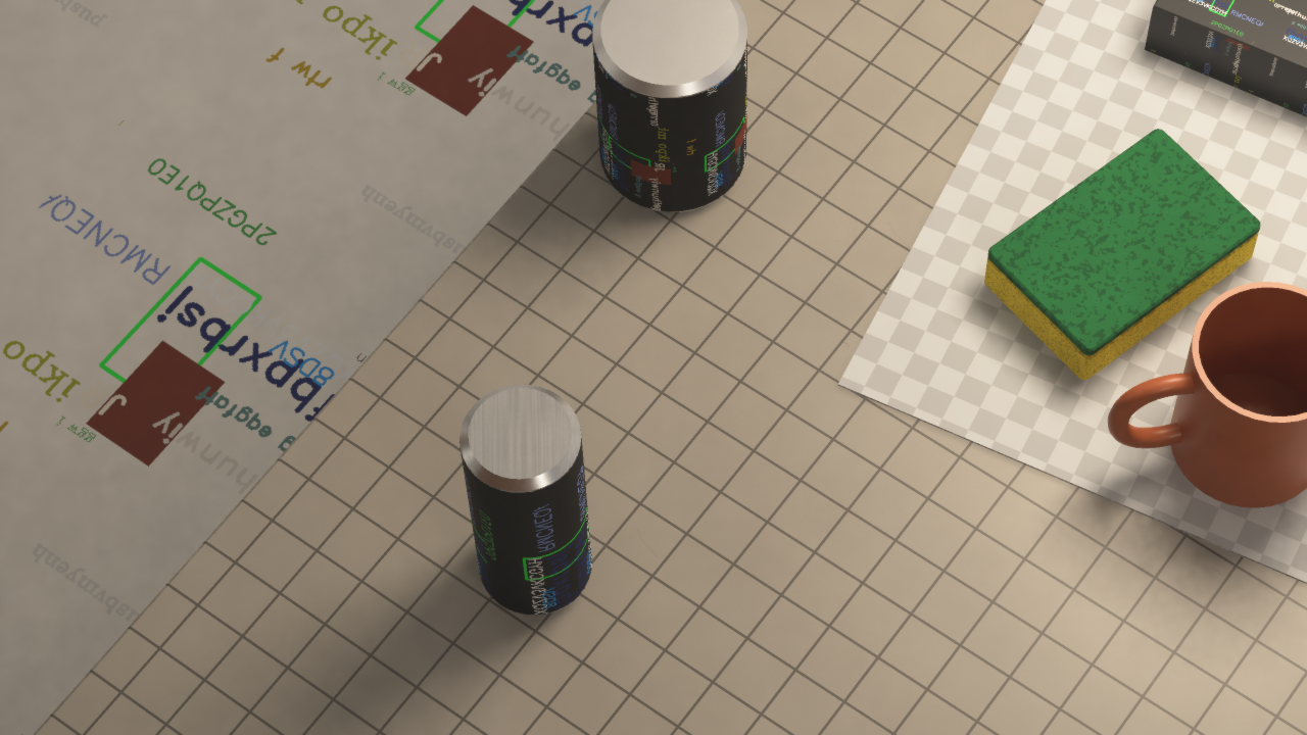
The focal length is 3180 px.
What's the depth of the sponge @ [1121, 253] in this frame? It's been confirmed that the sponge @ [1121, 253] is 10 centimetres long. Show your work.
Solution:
Real size ~ 10.0 cm (given)
Edge pixels: (1025, 323), (1217, 181)
Apparent size = sqrt((1217 - 1025)**2 + (323 - 181)**2) = 239 px
Depth = focal length * real size / apparent size = 3180 * 10.0 / 239 = 133.1 cm
